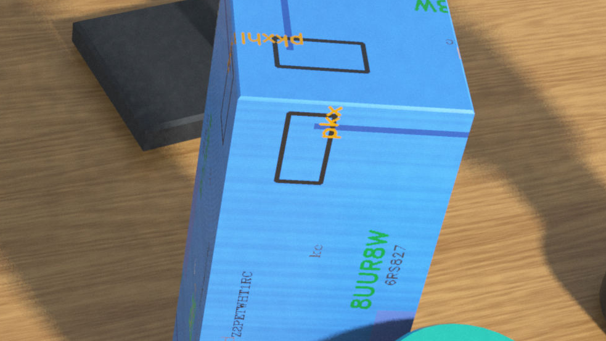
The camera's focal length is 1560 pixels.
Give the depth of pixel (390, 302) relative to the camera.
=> Around 0.518 metres.
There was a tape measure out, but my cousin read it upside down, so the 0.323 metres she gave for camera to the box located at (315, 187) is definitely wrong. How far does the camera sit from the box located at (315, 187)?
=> About 0.478 metres from the camera.
